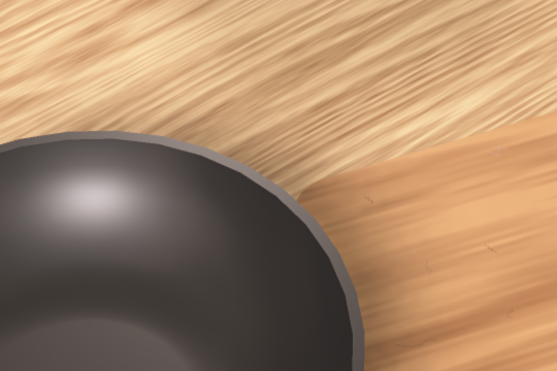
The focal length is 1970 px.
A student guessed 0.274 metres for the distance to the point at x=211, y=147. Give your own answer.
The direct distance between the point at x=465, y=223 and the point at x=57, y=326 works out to 0.118 metres.
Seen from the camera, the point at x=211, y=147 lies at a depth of 0.582 metres.
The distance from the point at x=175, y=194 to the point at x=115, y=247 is 0.023 metres.
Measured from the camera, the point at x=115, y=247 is 0.548 metres away.
